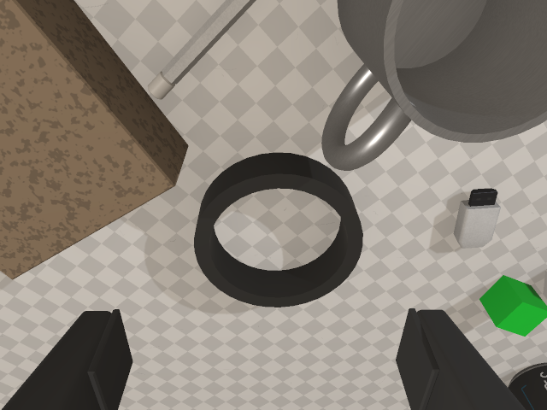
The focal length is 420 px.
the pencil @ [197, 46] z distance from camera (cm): 18.7
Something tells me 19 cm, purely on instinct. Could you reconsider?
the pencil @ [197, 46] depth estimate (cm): 18.7
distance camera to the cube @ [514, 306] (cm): 26.4
